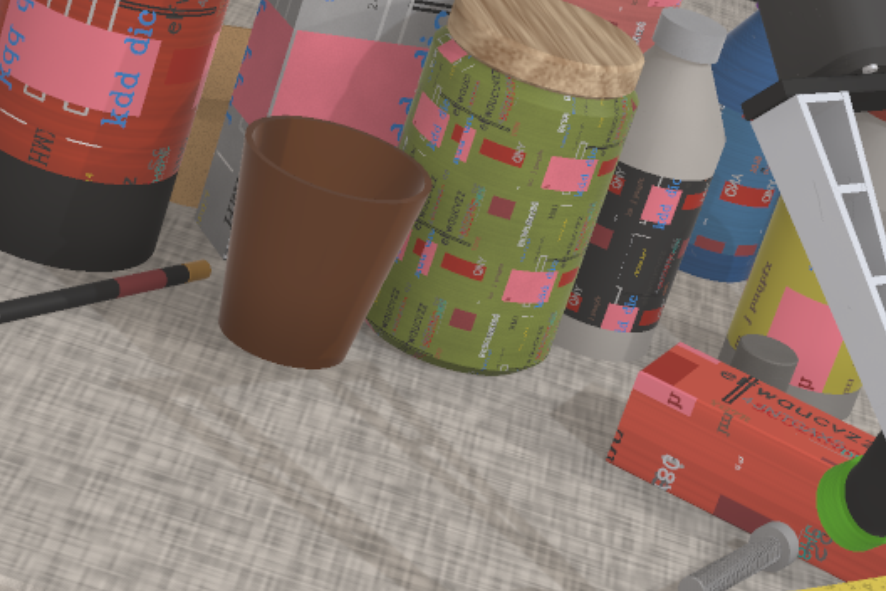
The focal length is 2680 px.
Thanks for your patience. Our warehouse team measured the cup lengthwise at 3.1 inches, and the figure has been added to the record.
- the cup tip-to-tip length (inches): 3.1
